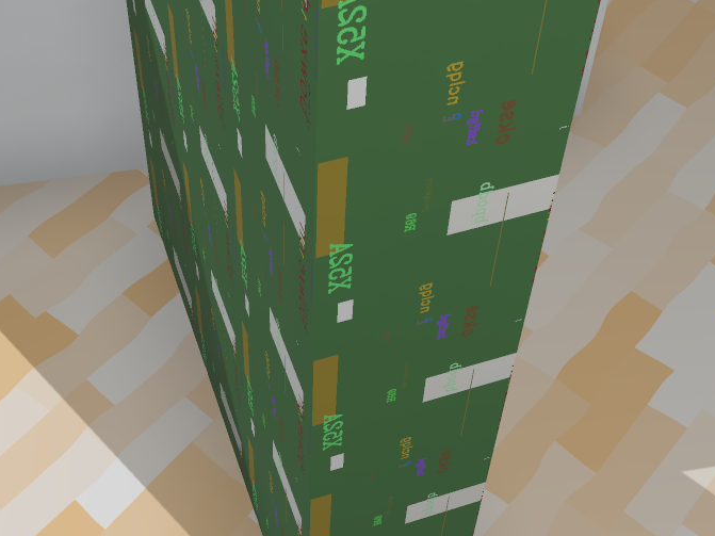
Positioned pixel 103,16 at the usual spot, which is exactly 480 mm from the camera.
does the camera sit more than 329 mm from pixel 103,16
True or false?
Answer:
true
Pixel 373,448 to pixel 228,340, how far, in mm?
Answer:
approximately 95 mm
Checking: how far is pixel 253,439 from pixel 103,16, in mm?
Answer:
approximately 173 mm
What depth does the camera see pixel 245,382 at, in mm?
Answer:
approximately 392 mm
